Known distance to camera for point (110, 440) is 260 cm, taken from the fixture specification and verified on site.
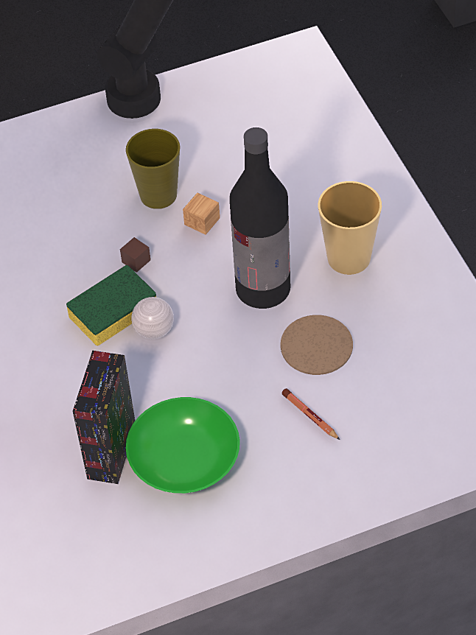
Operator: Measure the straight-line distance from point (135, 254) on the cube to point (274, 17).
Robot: 175 cm
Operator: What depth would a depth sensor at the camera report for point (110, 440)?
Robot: 260 cm
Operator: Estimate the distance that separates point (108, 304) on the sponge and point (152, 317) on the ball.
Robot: 10 cm
